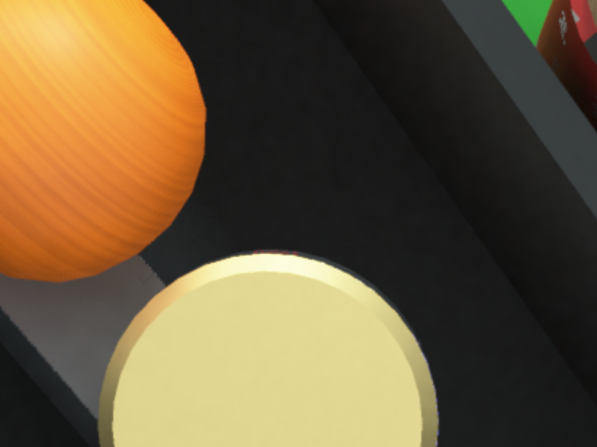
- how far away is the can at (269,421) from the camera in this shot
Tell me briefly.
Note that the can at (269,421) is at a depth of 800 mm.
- 800 mm.
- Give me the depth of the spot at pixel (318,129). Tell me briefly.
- 922 mm.
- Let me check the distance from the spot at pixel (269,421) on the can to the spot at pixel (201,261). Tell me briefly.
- It comes to 118 mm.
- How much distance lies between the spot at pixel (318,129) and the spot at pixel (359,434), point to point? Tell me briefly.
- It comes to 146 mm.
